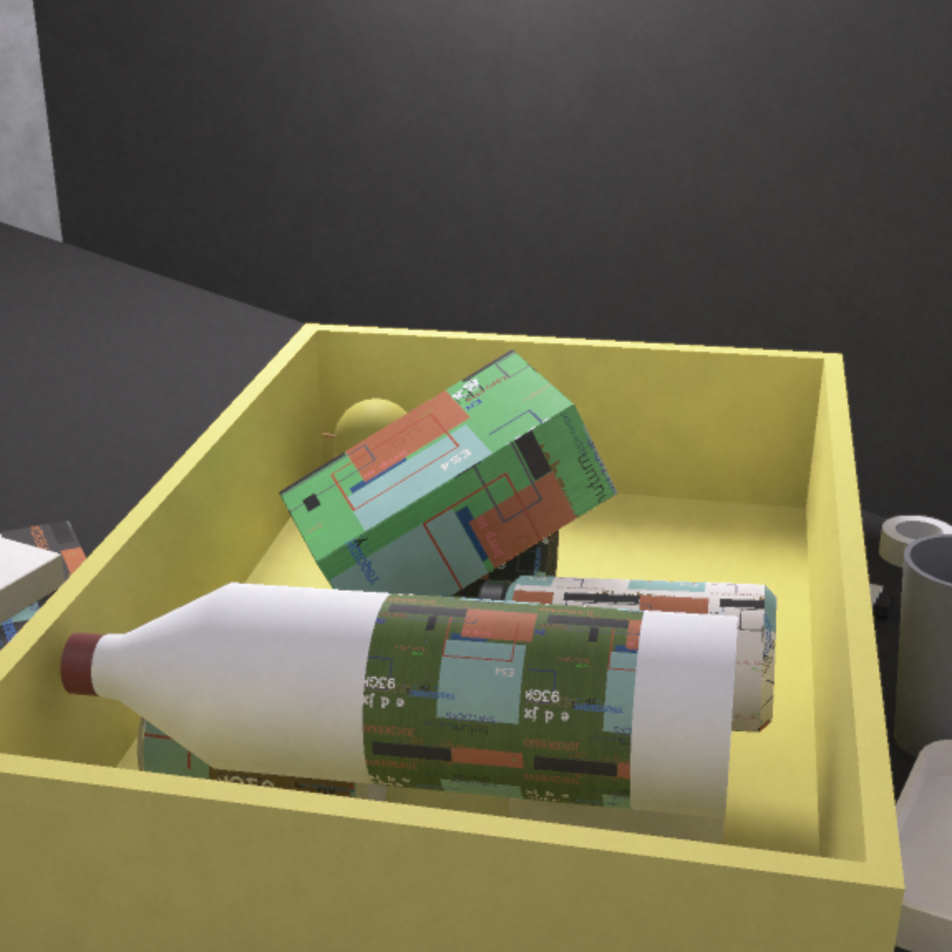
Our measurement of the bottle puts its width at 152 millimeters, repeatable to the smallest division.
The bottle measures 152 millimeters across.
